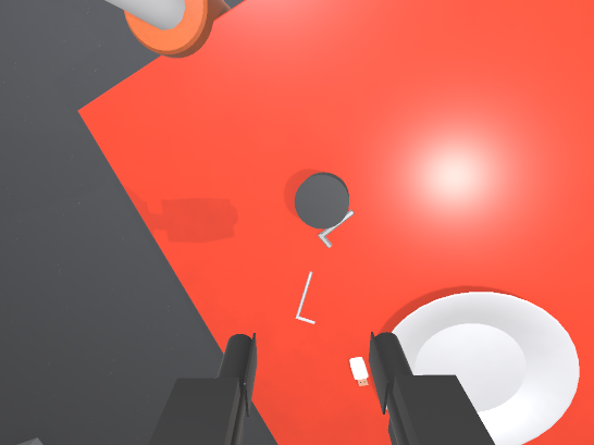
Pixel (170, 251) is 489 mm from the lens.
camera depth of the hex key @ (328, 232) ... 438 mm
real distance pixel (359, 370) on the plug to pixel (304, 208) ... 261 mm
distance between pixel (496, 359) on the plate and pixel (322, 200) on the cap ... 332 mm
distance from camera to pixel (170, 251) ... 489 mm
